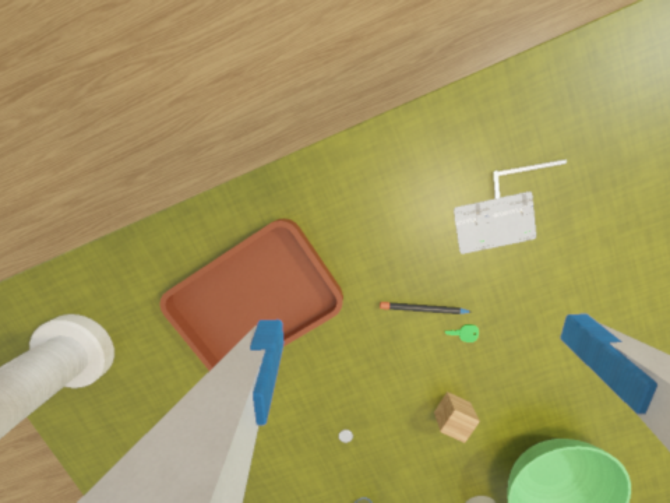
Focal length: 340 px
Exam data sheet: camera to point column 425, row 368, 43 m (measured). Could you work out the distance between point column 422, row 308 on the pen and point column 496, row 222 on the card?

12.8 centimeters

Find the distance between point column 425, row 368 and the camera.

I think there's been a mix-up: it looks like 42.6 centimeters, not 43 m.

